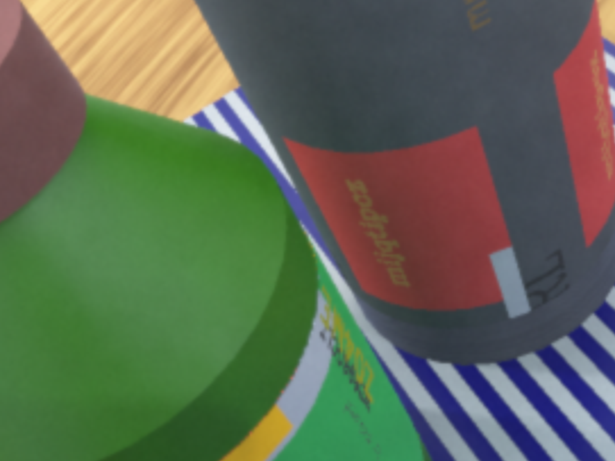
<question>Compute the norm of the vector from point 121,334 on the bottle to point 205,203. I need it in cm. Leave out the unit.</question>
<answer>2</answer>
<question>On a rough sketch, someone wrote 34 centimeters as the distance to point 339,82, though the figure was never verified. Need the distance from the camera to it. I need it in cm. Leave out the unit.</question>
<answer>14.1</answer>
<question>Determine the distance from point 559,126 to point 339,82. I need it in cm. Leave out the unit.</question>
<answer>4.2</answer>
